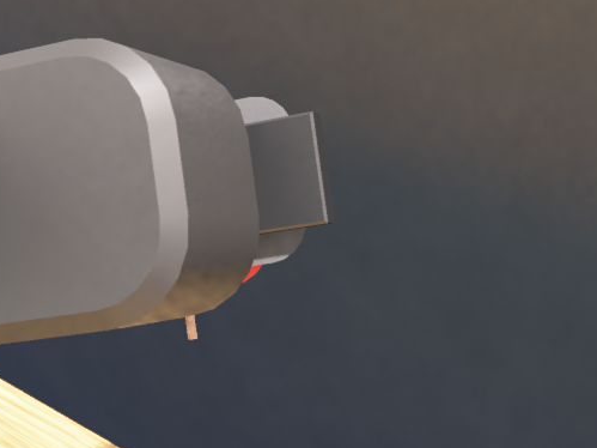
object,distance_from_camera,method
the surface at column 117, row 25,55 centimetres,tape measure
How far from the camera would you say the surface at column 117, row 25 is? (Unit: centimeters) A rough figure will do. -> 55 centimetres
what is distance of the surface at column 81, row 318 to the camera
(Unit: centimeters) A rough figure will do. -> 15 centimetres
